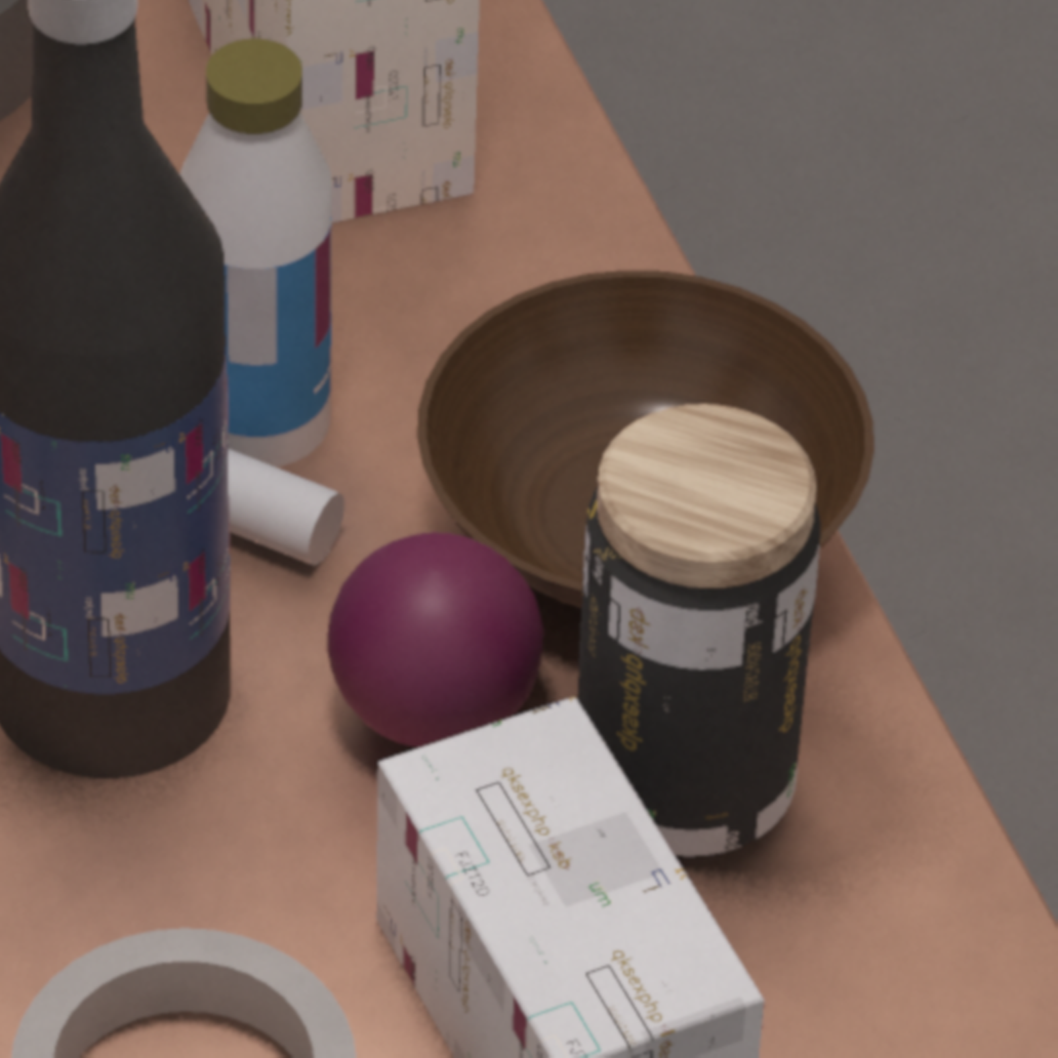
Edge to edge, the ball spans 0.06m.
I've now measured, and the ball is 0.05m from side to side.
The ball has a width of 0.05m.
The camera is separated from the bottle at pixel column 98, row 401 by 1.2m.
